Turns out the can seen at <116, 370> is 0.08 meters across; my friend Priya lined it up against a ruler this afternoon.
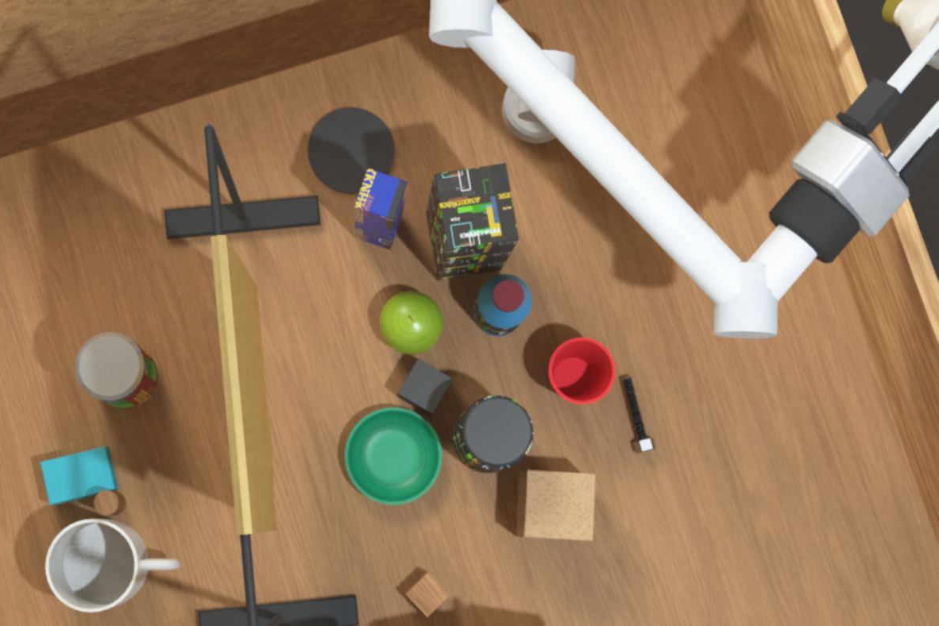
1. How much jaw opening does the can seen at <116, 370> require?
0.08 meters
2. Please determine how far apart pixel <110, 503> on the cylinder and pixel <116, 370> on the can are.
0.18 meters
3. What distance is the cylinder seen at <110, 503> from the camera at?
2.08 meters
